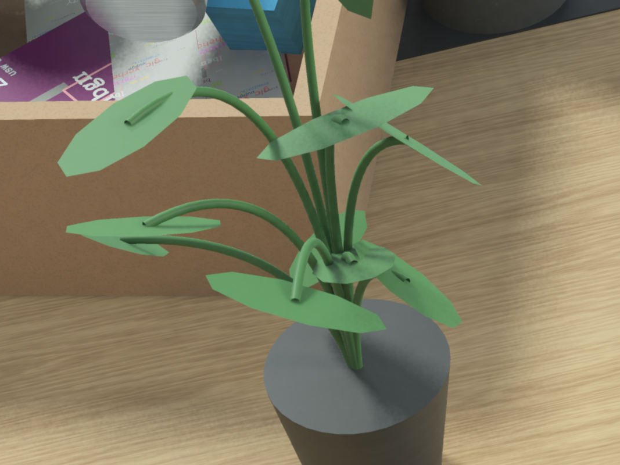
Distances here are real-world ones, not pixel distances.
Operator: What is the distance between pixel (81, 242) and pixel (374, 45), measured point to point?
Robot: 19.7cm.
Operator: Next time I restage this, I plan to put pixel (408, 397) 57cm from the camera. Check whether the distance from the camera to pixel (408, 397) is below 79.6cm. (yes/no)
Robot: No.
